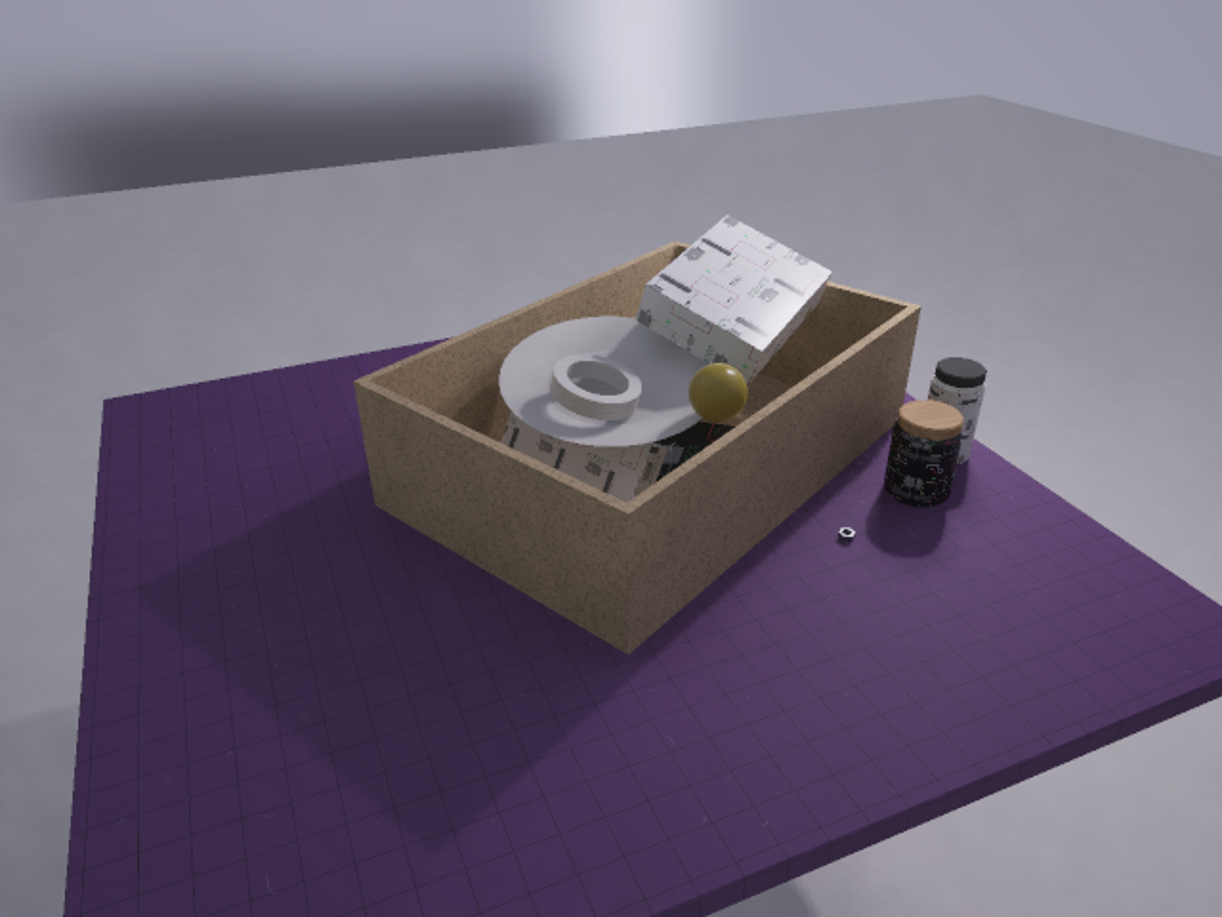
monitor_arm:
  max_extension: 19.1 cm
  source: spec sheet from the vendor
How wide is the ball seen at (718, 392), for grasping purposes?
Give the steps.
Distance from the camera ≈ 102.9 cm
Opposite edges: (690, 392), (747, 392)
Apparent size = 747 − 690 = 57 px
Focal length ≈ 930 px
True size = distance from the camera × apparent size ÷ focal length = 102.9 × 57 ÷ 930 = 6.3 cm
